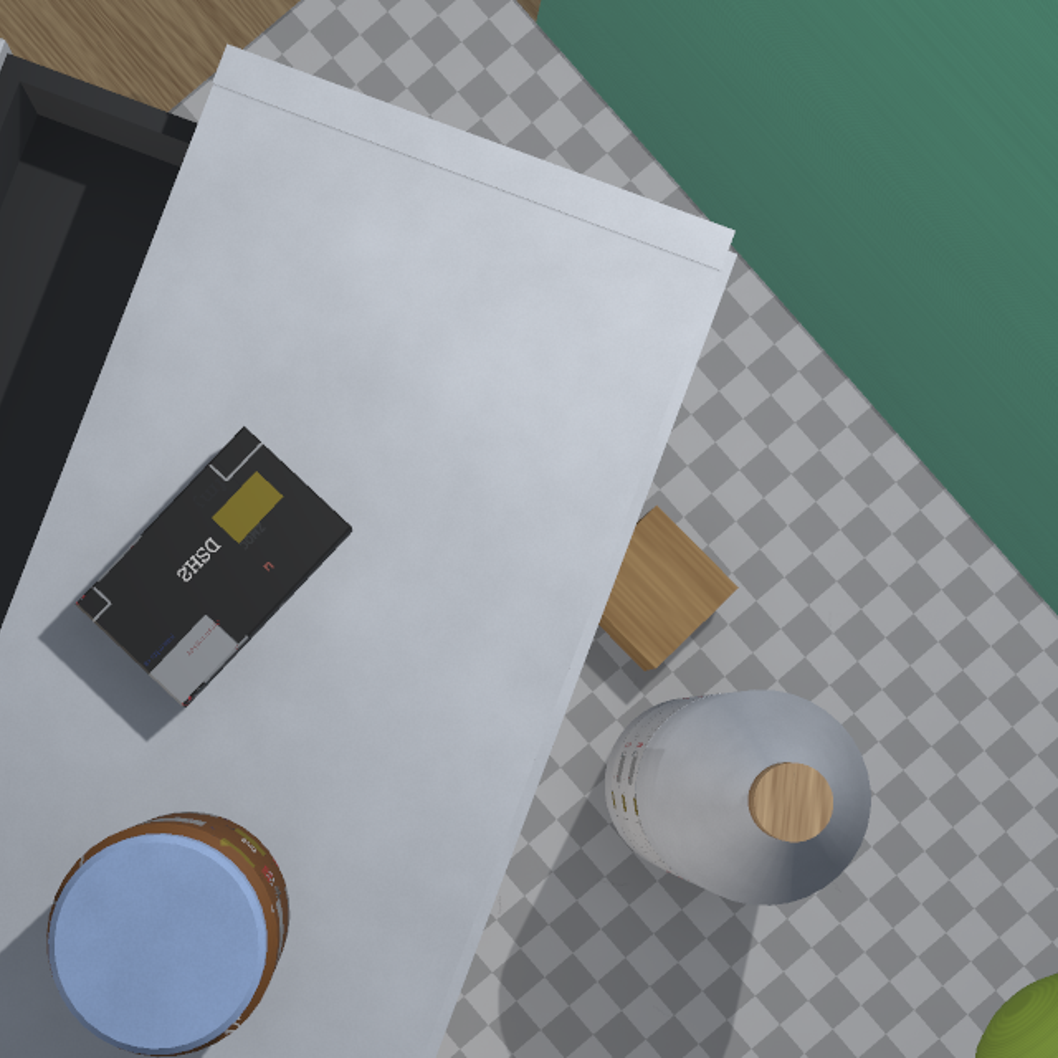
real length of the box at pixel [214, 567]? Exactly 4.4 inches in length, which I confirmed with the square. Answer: You said it's 4.4 inches.
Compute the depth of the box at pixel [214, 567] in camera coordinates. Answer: That's 46.8 inches.
